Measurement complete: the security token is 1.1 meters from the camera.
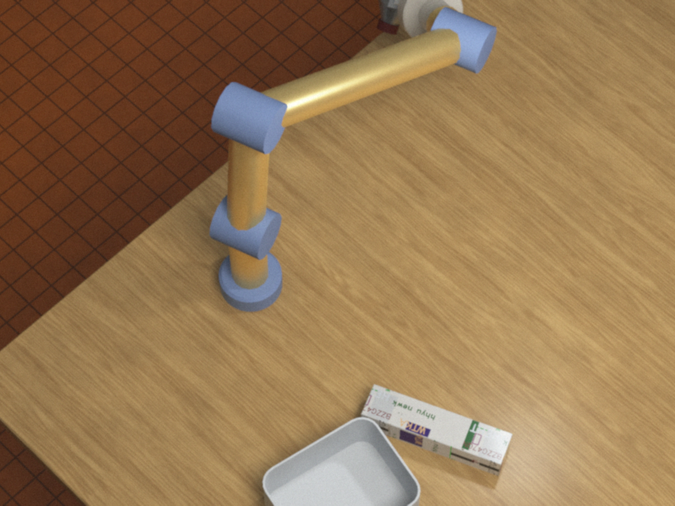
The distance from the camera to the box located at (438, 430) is 2.35 meters.
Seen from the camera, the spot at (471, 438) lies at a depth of 2.34 meters.
